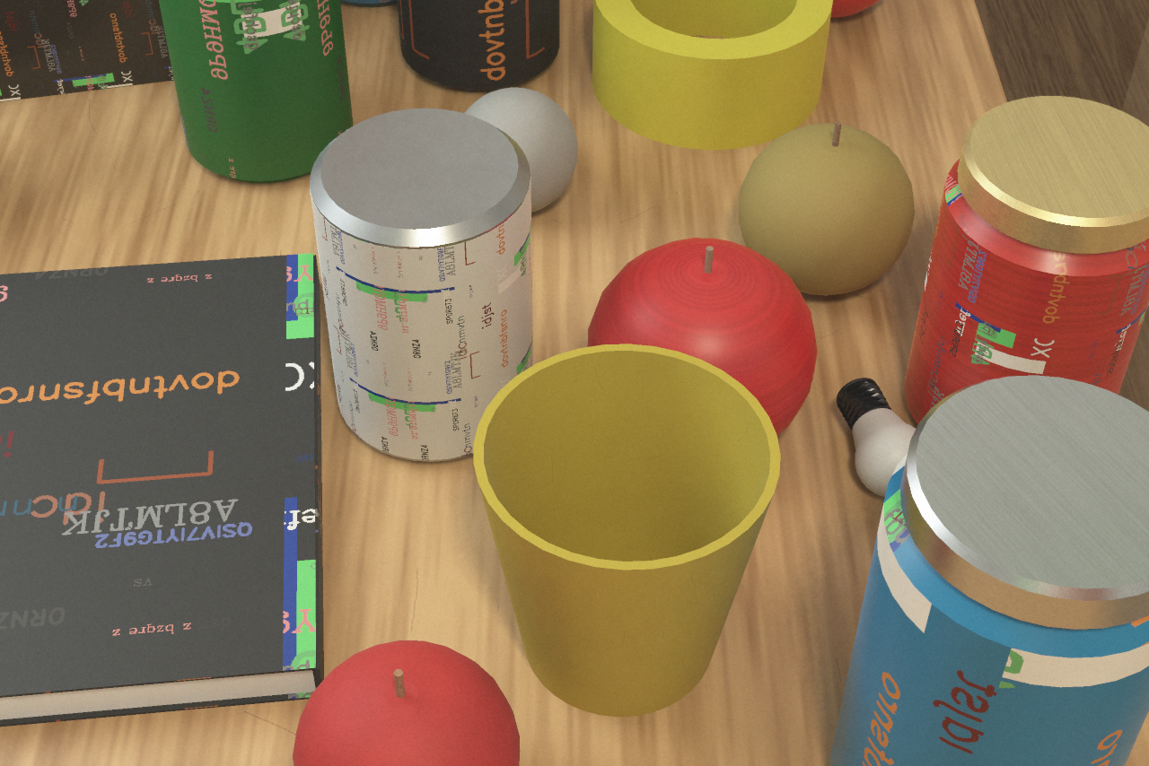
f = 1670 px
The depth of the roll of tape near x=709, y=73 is 72 cm.
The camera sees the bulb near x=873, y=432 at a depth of 59 cm.
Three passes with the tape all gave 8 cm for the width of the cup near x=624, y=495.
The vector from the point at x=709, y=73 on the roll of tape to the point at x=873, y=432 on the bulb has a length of 19 cm.
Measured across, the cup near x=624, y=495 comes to 8 cm.
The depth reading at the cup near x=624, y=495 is 53 cm.
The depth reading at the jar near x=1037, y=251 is 51 cm.
